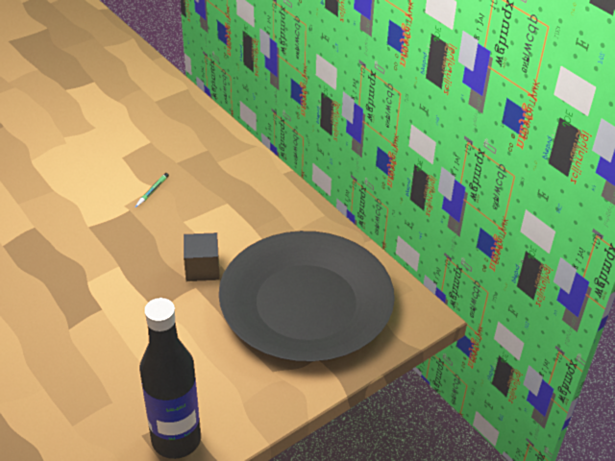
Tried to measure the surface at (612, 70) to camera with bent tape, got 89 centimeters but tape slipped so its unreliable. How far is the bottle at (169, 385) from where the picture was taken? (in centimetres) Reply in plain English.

Close to 102.2 centimeters.

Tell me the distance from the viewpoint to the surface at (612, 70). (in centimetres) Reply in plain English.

Looks like 134.1 centimeters.

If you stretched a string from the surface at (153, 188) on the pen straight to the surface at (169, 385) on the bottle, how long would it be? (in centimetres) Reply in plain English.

Around 49.3 centimeters.

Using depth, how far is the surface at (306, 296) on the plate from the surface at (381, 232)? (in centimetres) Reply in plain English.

They're about 74.9 centimeters apart.

